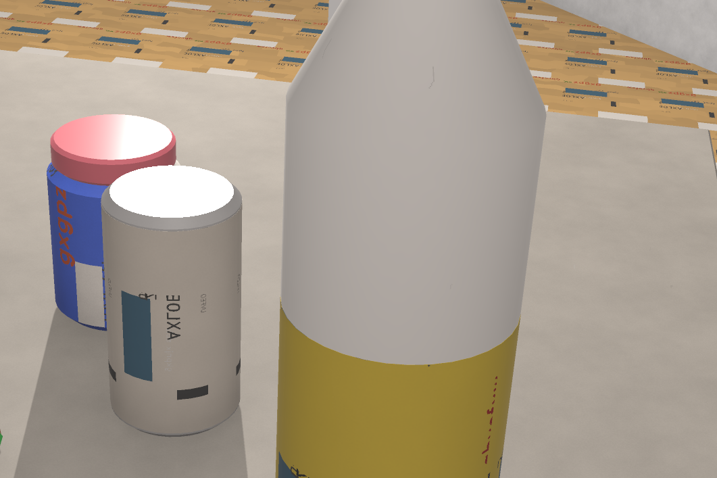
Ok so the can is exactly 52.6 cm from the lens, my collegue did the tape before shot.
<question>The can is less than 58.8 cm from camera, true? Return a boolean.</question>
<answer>true</answer>
